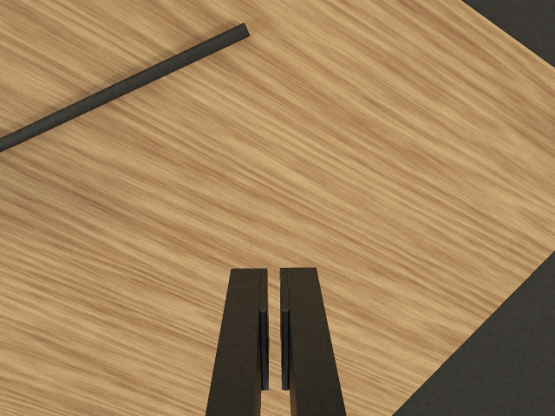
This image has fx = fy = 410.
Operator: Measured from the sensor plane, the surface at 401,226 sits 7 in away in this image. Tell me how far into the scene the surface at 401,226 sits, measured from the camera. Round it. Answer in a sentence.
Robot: The depth is 7 in.
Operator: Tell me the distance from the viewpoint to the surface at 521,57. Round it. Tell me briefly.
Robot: 6 in.
